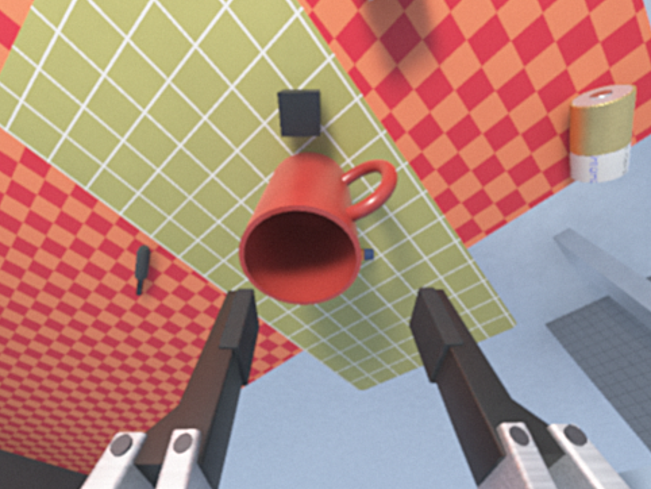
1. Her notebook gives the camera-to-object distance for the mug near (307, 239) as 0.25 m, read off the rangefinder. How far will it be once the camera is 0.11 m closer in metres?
0.14 m
